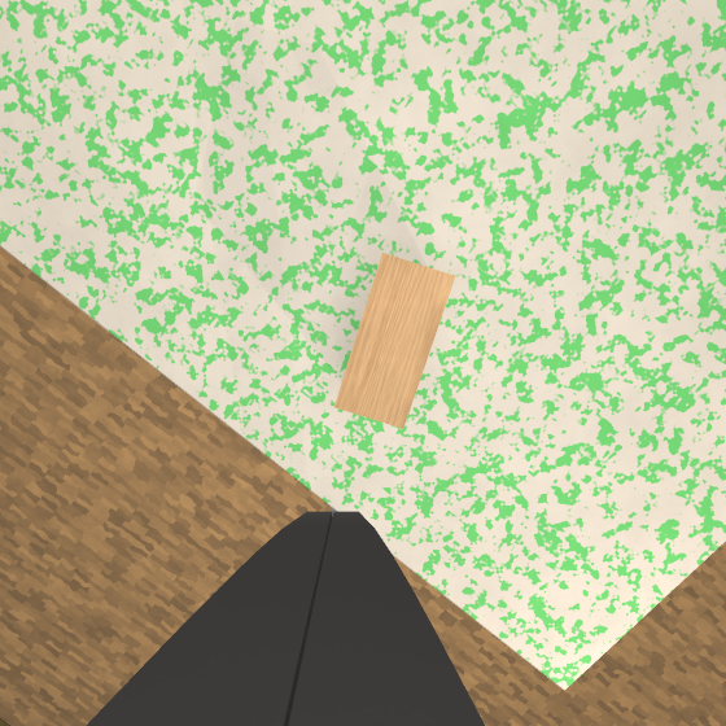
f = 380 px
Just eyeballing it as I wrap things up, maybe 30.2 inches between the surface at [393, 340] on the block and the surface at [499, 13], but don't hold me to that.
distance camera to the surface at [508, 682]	51.5 inches
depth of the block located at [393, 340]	10.5 inches
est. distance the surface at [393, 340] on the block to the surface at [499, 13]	11.2 inches
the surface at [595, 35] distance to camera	12.2 inches
